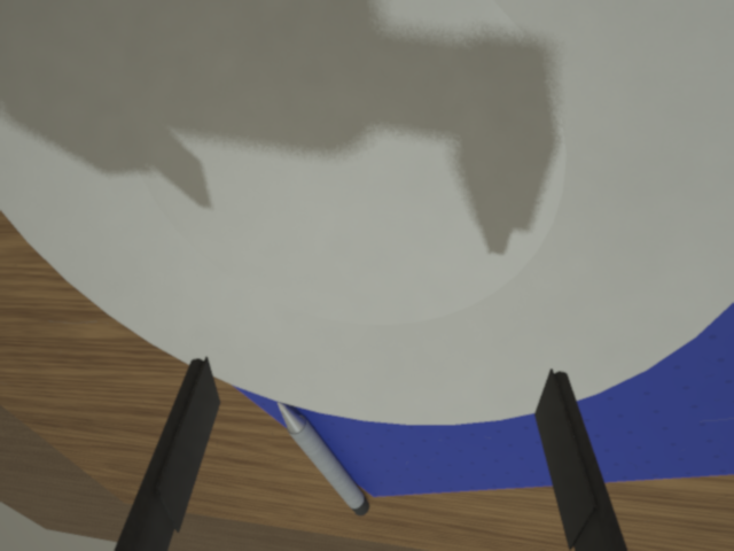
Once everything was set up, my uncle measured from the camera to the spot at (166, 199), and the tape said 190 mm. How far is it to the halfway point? 95 mm
